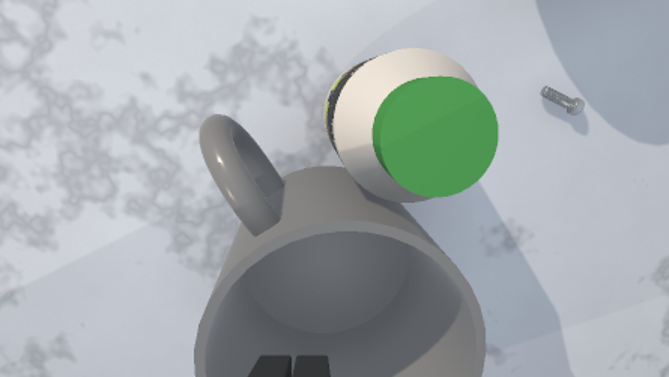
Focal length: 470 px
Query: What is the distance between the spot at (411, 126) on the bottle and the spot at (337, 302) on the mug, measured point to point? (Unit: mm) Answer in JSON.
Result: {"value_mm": 130}
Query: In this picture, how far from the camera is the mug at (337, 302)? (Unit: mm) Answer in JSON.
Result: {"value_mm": 224}
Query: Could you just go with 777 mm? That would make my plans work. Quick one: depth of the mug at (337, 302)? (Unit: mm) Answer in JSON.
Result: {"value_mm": 224}
